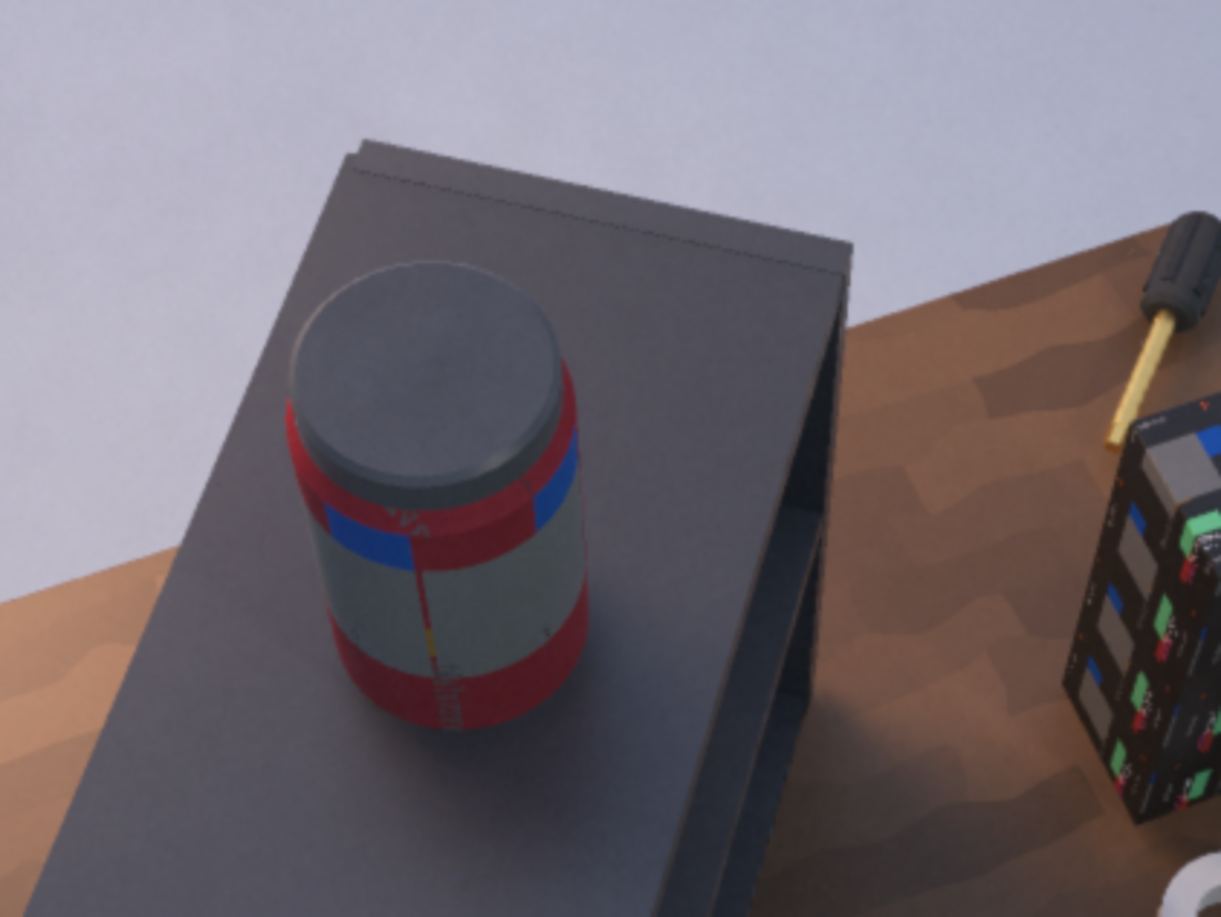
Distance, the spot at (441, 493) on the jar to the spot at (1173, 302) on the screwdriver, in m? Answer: 0.596 meters.
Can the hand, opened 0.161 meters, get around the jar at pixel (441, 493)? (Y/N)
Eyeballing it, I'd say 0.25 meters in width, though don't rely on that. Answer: Y.
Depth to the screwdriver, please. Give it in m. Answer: 1.164 meters.
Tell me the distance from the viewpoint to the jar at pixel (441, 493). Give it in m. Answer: 0.648 meters.
